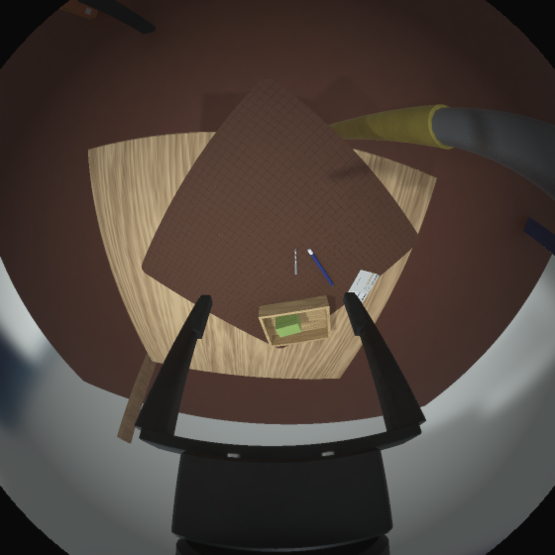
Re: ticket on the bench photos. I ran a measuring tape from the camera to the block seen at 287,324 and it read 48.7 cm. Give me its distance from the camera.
Depth: 48.7 cm.

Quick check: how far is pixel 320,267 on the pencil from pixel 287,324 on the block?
15.3 cm

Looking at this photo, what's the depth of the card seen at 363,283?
It's 47.2 cm away.

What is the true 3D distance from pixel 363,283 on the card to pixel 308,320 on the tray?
It comes to 16.5 cm.

